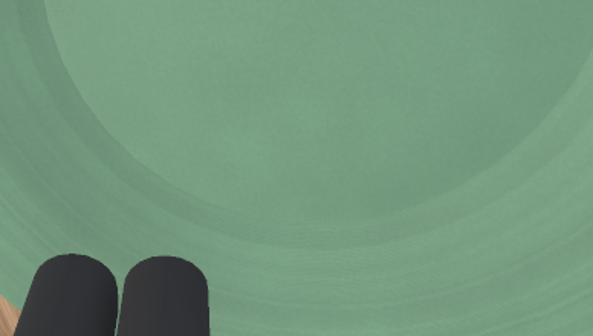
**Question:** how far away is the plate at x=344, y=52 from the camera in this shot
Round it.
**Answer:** 0.13 meters

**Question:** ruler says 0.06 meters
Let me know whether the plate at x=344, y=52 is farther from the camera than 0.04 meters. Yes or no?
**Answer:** yes

